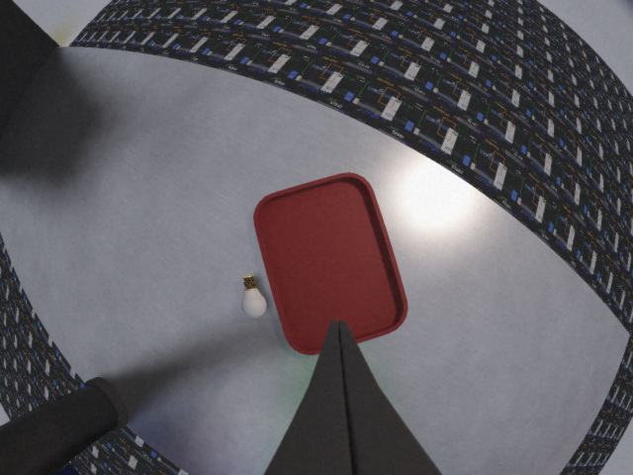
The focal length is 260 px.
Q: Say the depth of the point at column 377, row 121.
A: Approx. 48.6 inches.
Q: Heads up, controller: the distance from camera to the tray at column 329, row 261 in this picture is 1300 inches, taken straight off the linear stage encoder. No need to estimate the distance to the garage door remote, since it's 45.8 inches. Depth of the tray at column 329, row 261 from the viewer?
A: That 1300 inches doesn't fit this picture. I'd estimate 10.3 inches.
